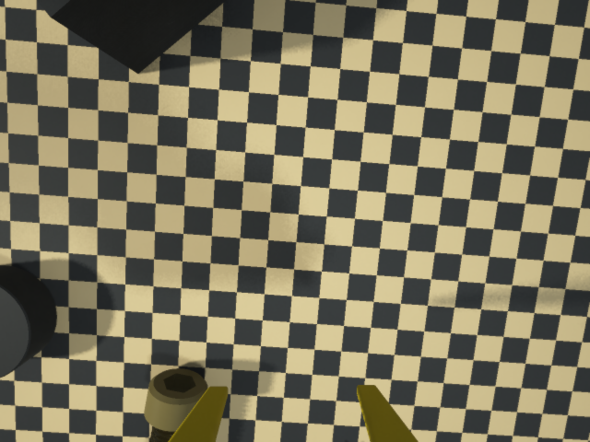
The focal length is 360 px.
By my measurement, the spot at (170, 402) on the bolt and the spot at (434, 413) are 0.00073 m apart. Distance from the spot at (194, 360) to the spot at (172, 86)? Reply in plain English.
My estimate is 0.154 m.
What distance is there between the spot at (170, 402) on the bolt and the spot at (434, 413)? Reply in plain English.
Roughly 0.153 m. The 0.00073 m figure must have the wrong number or unit.
